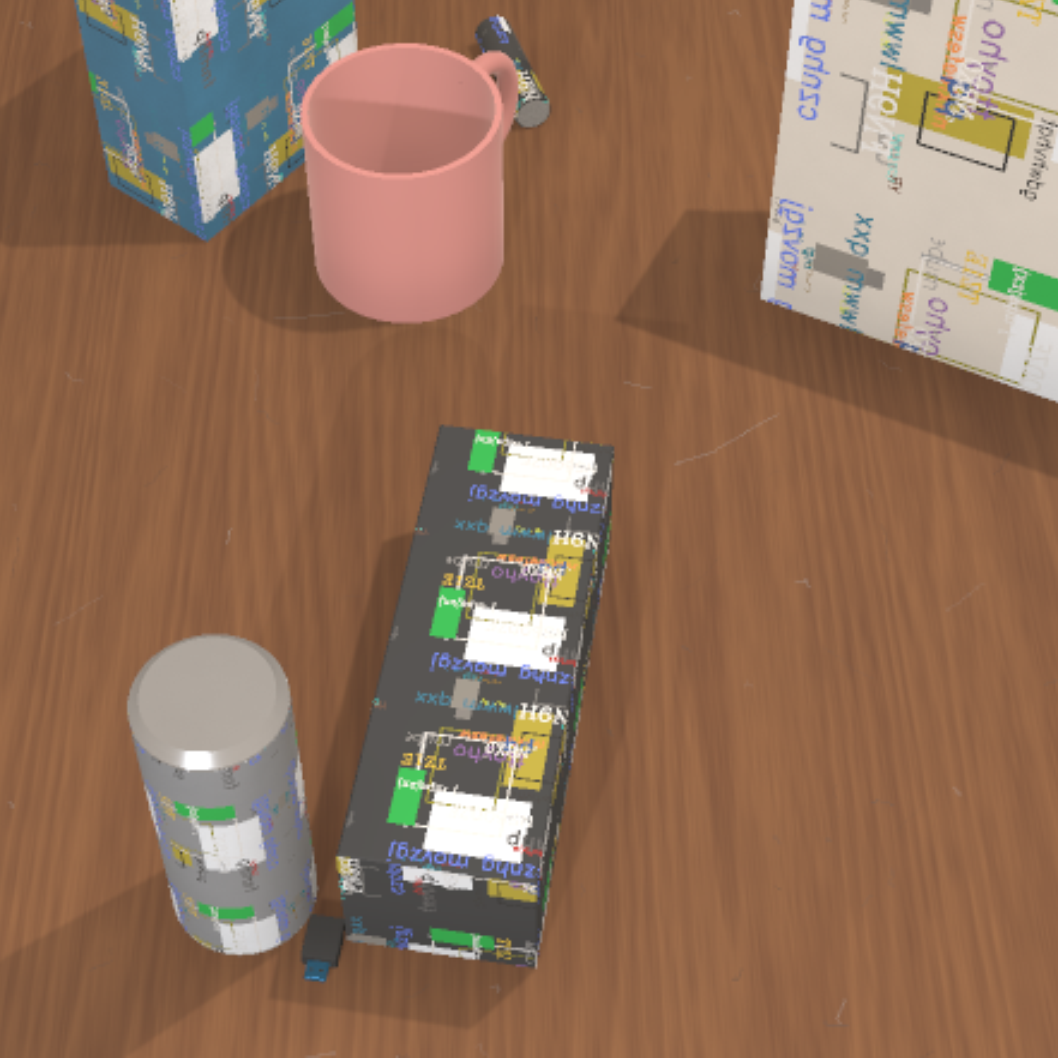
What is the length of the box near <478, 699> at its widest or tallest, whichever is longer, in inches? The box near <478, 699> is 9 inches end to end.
9 inches
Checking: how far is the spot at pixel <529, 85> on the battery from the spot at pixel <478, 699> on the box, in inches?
17 inches
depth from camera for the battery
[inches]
48 inches
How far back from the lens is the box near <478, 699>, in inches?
36 inches
